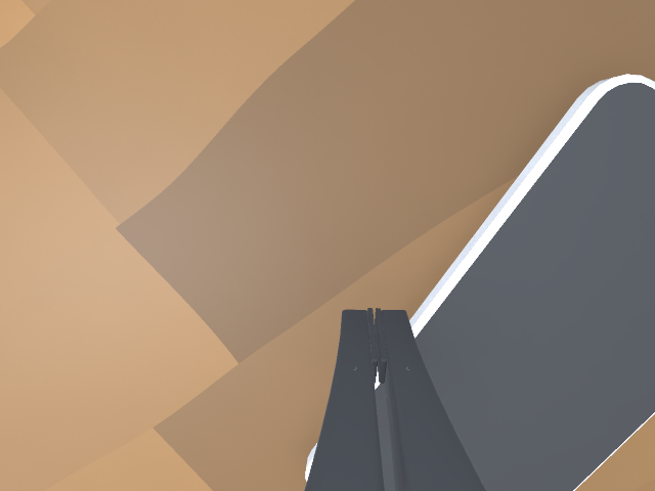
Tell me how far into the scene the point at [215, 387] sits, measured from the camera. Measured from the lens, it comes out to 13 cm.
13 cm.
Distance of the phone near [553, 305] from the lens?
~10.6 cm.
